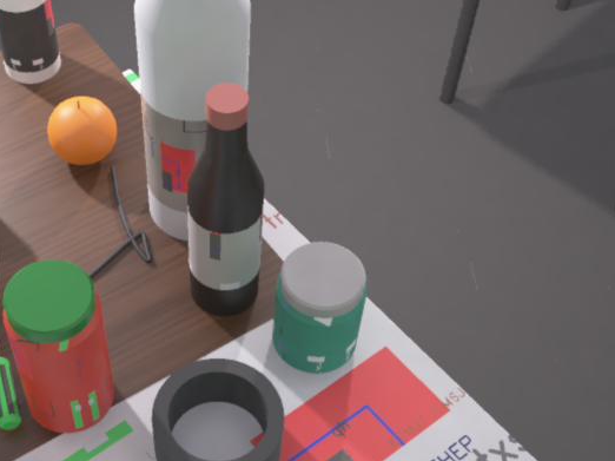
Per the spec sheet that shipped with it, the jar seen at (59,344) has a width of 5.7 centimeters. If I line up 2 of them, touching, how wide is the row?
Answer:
It works out to 11.4 centimeters.
